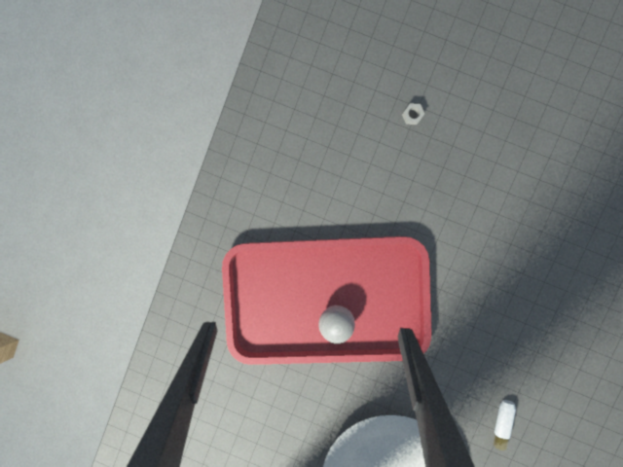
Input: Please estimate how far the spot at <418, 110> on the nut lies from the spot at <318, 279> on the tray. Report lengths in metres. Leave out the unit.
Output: 0.217
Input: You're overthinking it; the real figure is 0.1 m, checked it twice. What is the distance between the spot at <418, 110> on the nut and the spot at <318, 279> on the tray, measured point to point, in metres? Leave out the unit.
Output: 0.1
